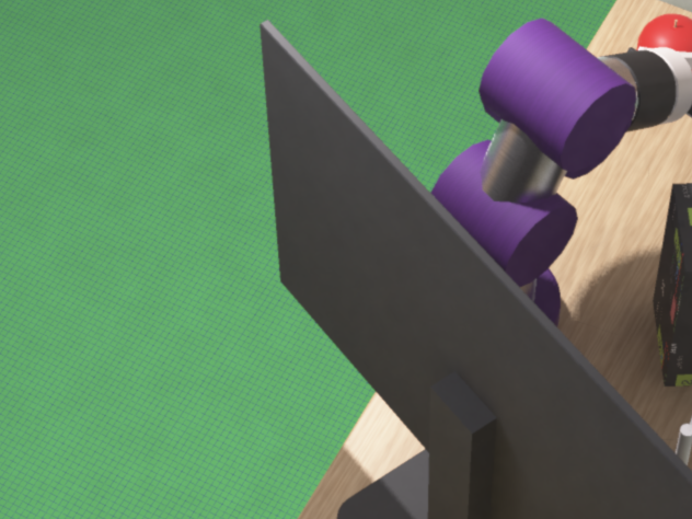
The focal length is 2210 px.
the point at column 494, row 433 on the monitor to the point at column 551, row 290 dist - 0.4 m
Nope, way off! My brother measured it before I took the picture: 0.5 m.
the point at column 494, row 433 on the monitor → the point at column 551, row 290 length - 0.5 m
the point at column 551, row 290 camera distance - 2.8 m
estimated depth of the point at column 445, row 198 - 2.7 m
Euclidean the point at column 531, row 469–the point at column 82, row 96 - 2.4 m
